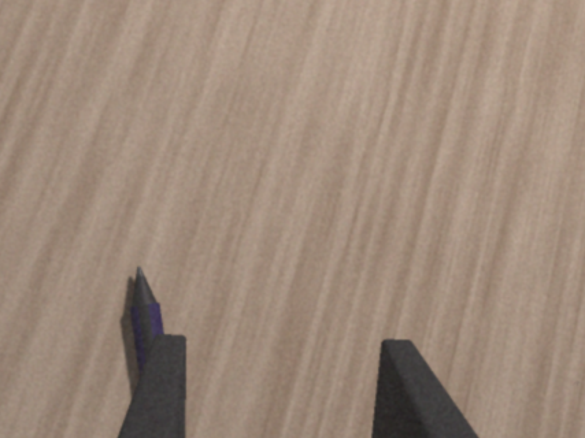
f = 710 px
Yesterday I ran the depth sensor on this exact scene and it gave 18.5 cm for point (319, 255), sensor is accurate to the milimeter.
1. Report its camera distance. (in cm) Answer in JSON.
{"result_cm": 18.5}
